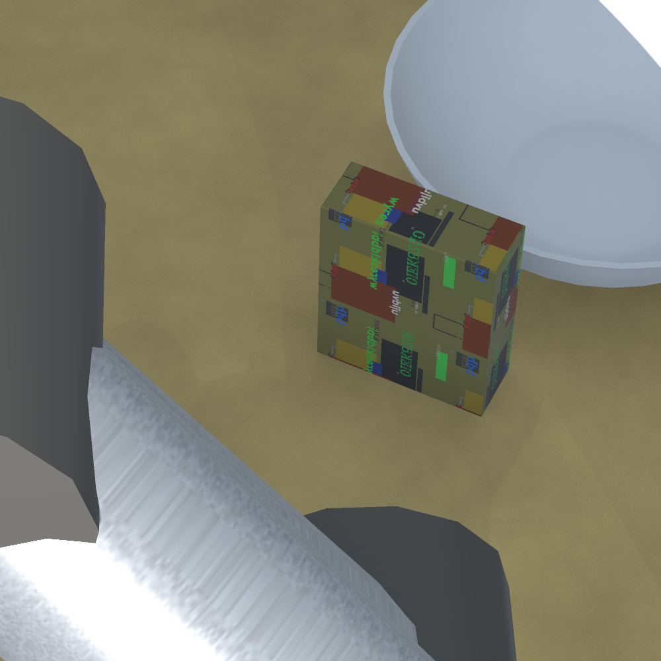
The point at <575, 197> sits 42in from the camera.
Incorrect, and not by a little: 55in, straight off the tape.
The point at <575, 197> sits 55in from the camera.
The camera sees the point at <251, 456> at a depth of 51in.
